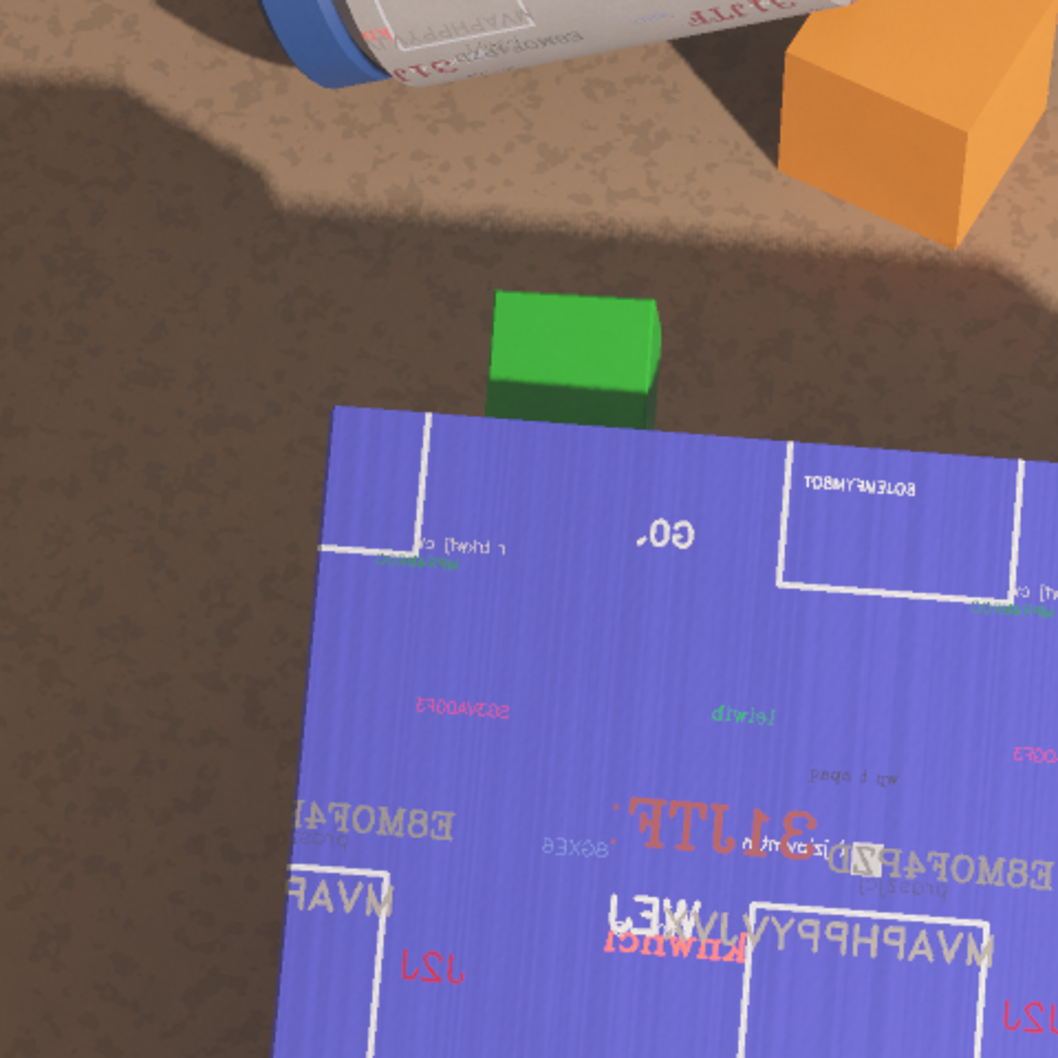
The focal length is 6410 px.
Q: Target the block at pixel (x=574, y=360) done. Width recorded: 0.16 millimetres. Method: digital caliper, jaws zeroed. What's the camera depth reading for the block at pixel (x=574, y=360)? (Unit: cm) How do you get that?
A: 0.16 millimetres can't be right, so I'll go by the picture.
True size ≈ 3.0 cm
Opposite edges: (491, 353), (658, 365)
Size in the image = √((658 - 491)² + (365 - 353)²) = 167 px
Depth = focal length × true size / size in the image = 6410 × 3.0 / 167 = 115.1 cm
